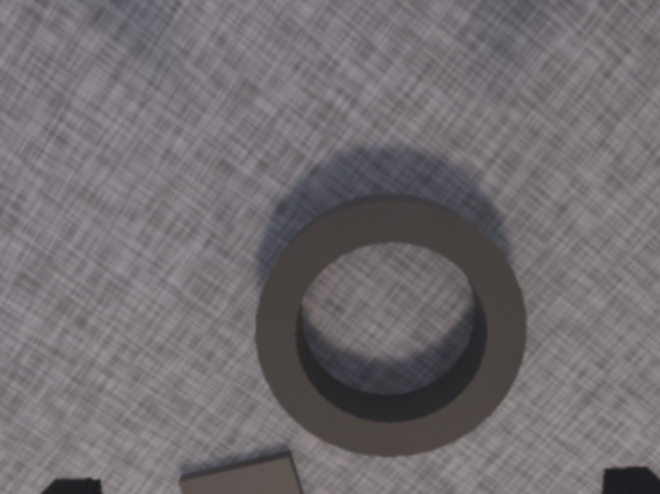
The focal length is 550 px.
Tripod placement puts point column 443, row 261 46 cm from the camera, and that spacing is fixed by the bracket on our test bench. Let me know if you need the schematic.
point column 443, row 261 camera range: 46 cm
